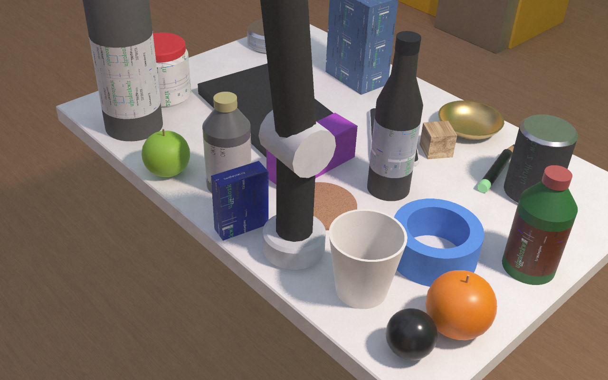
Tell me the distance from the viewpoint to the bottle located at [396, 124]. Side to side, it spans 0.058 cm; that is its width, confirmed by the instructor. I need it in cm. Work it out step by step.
0.058 cm can't be right, so I'll go by the picture.
Actual size ≈ 5.8 cm
Edges: (375, 113), (421, 118)
Size in pixels = sqrt((421 - 375)^2 + (118 - 113)^2) = 46 px
Focal length ≈ 700 px
Distance from the camera = focal length * actual size / size in pixels = 700 * 5.8 / 46 = 88.3 cm
